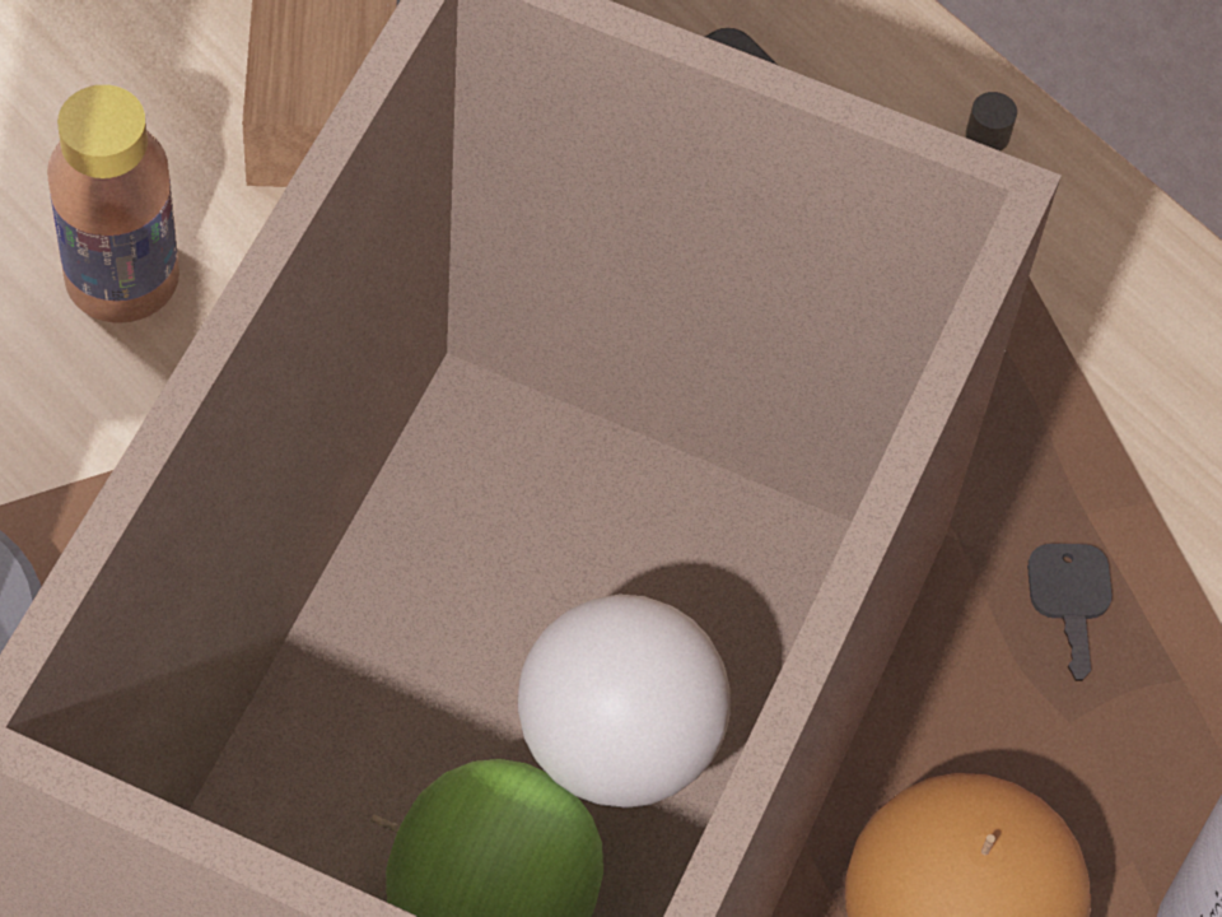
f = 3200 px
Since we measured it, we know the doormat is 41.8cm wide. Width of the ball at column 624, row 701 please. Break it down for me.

Depth ≈ 99.3 cm
Edge pixels: (518, 701), (728, 701)
Size in the image = 728 − 518 = 210 px
True size = depth × size in the image / focal length = 99.3 × 210 / 3200 = 6.5 cm
